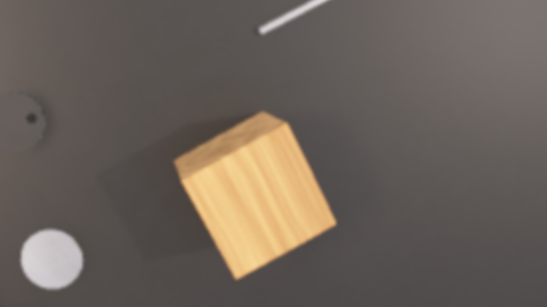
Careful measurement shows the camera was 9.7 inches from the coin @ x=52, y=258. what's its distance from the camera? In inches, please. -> 9.7 inches
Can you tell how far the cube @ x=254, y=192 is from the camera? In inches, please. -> 8.7 inches
